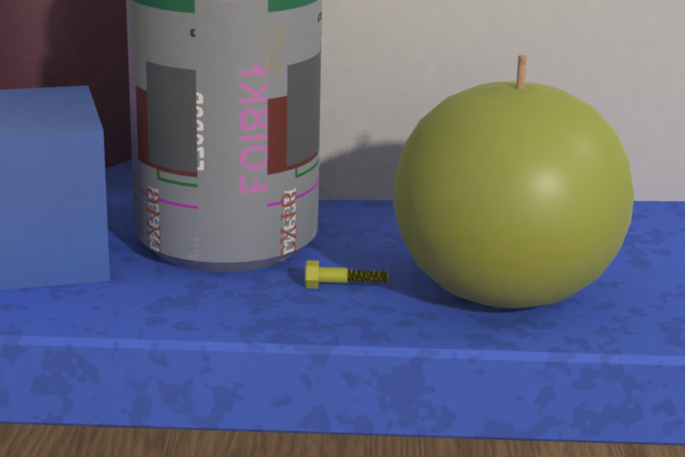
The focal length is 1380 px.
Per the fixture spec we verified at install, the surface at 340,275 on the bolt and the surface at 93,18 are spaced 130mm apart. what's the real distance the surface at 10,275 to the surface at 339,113 116mm
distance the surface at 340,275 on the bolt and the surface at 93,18 130mm
